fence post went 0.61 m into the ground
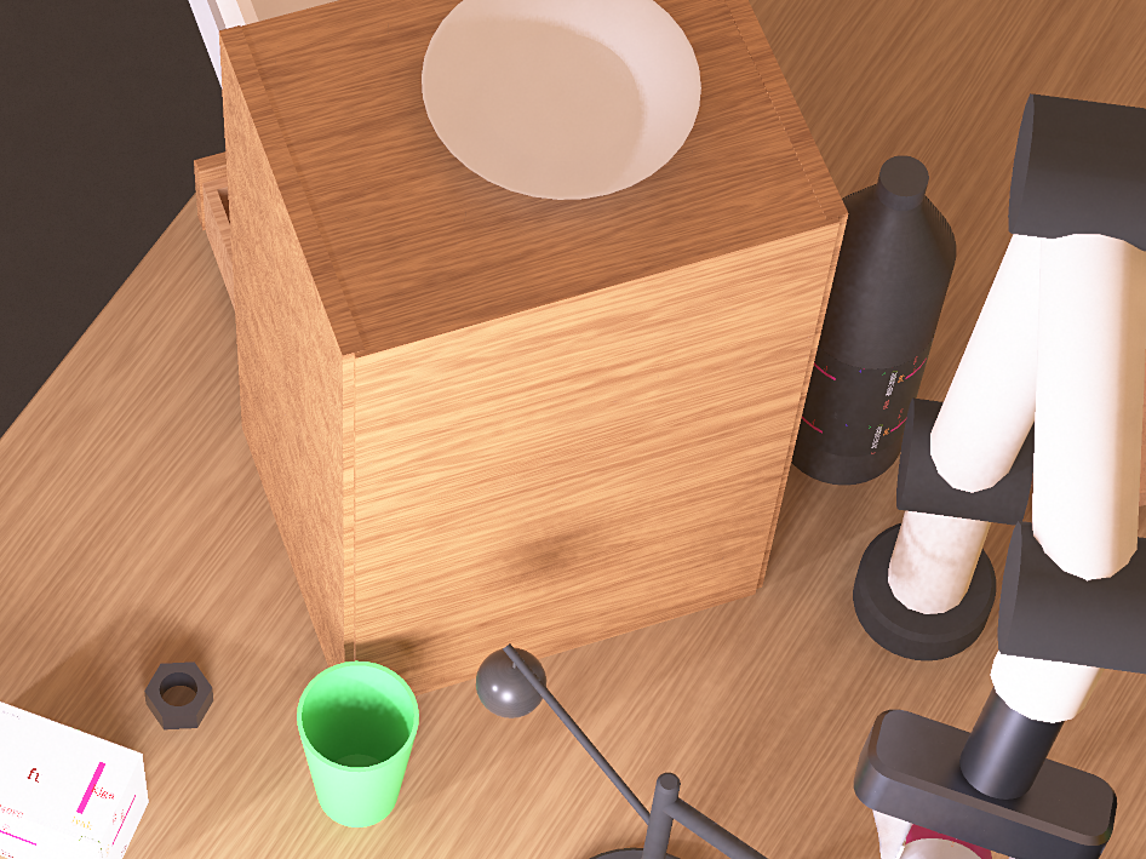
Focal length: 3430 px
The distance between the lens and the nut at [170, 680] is 2.25 m.
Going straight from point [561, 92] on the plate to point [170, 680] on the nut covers 0.53 m.
